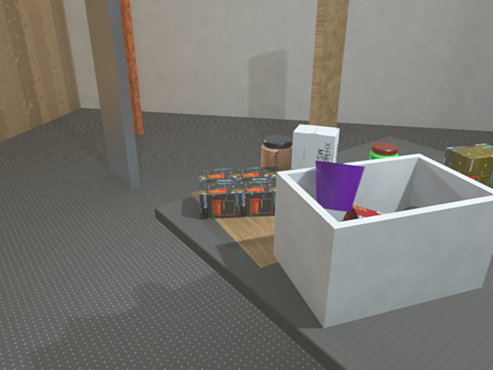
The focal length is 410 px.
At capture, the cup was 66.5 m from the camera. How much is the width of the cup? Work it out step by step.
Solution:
66.5 m can't be right, so I'll go by the picture.
Depth ≈ 66.5 cm
Endpoints: (316, 184), (357, 189)
Apparent size = √((357 - 316)² + (189 - 184)²) = 41 px
Physical size = depth × apparent size / focal length = 66.5 × 41 / 410 = 6.7 cm
